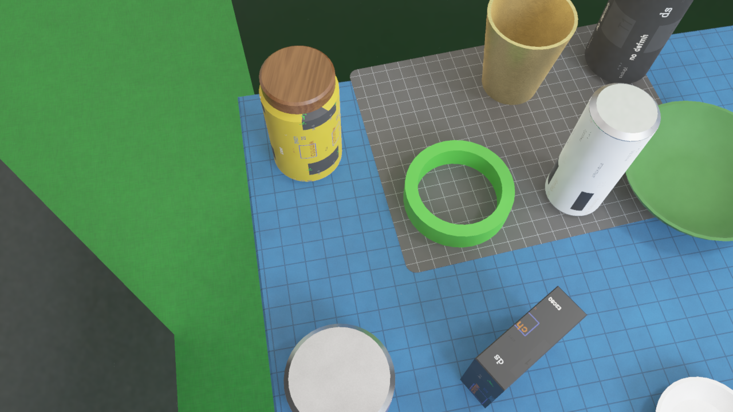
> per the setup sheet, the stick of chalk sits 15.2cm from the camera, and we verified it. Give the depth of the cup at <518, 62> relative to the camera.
~55.9cm
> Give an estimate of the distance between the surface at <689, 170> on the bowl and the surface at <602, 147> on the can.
~17.4cm
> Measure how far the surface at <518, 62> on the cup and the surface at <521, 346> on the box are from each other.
~25.8cm
